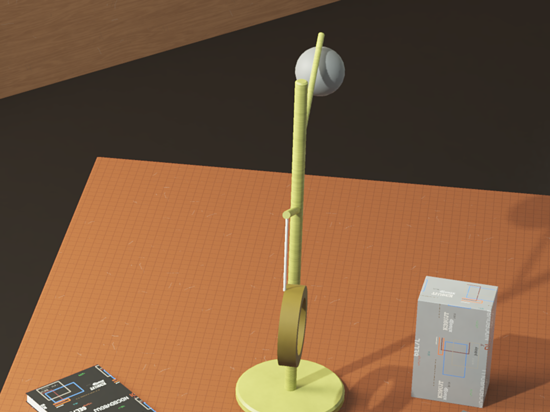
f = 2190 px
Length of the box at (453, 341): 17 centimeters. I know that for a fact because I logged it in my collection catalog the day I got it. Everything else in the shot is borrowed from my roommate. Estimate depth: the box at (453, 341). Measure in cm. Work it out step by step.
Physical span ≈ 17.0 cm (from the question)
Endpoints: (447, 402), (459, 281)
Apparent span = √((459 − 447)² + (402 − 281)²) = 122 px
Depth = focal length × physical span ÷ apparent span = 2190 × 17.0 ÷ 122 = 305.2 cm
